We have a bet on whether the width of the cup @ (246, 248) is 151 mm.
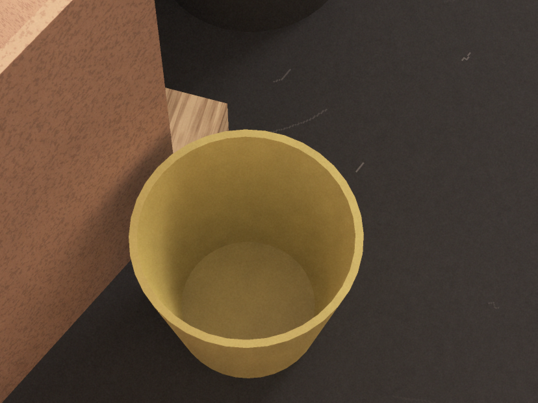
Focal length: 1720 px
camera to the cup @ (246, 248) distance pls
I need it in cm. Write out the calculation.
Real size ≈ 8.5 cm
Opposite edges: (149, 178), (335, 310)
Size in pixels = √((335 − 149)² + (310 − 178)²) = 228 px
Distance = focal length × real size / size in pixels = 1720 × 8.5 / 228 = 64.1 cm
